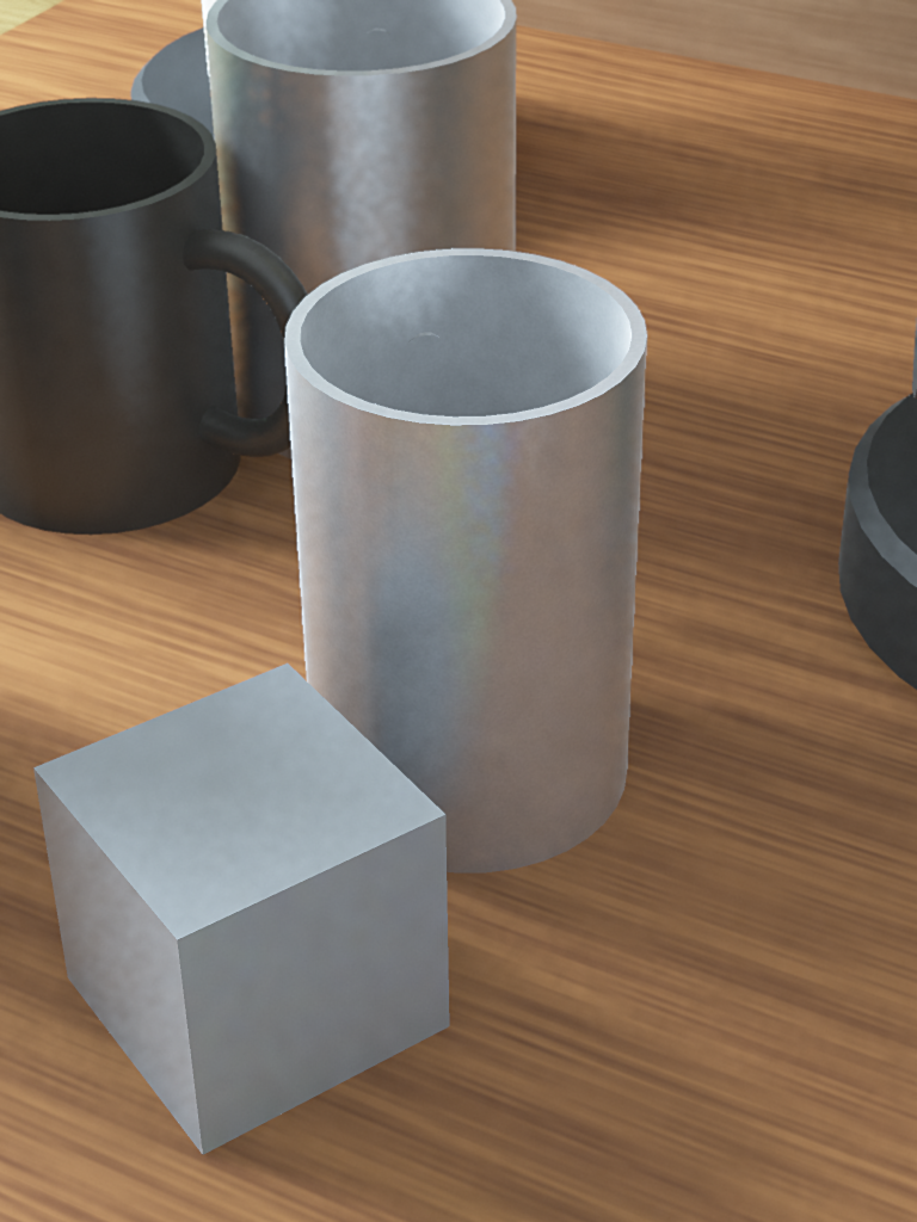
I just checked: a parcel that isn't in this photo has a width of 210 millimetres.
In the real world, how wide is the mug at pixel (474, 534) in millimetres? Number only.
69
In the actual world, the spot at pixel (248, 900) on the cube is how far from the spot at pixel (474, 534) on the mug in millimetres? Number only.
84
